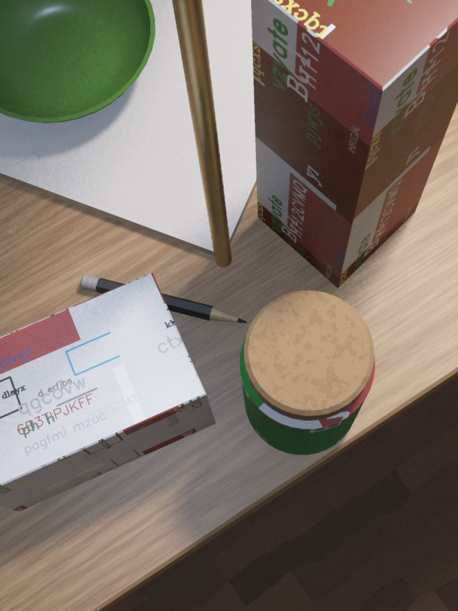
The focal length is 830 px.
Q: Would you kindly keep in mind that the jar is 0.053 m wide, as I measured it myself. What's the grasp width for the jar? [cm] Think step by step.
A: Real size ≈ 5.3 cm (as stated)
There's nothing to calculate: the width is 5.3 cm.
